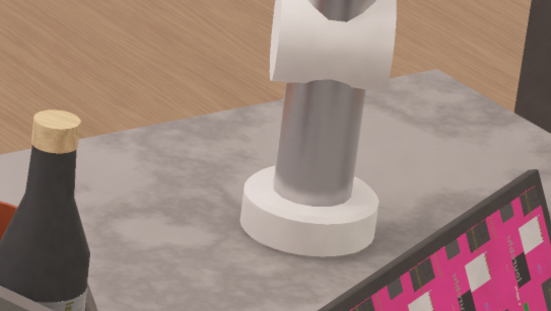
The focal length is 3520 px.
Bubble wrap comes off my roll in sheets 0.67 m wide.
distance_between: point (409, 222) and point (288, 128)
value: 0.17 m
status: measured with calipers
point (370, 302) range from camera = 2.48 m.
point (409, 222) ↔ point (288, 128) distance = 0.17 m.
